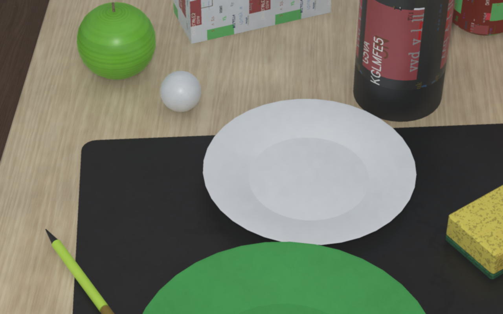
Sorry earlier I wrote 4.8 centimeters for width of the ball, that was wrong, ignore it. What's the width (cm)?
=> 3.9 centimeters
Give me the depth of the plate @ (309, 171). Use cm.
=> 118 centimeters
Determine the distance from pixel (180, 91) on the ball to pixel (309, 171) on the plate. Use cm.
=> 15 centimeters
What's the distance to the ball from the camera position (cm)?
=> 122.2 centimeters
